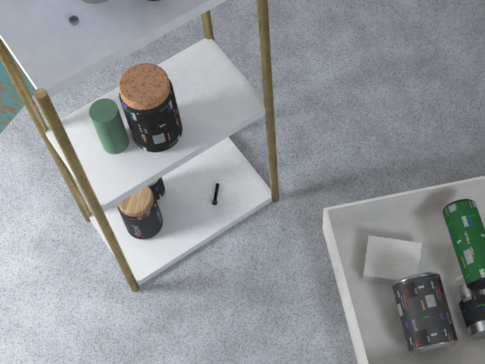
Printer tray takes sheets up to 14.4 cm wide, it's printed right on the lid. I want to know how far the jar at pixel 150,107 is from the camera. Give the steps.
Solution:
Real span ≈ 6.6 cm
Opposite edges: (125, 116), (175, 99)
Span in the image = √((175 - 125)² + (116 - 99)²) = 53 px
Focal length ≈ 820 px
Distance = focal length · real span / span in the image = 820 · 6.6 / 53 = 102.1 cm
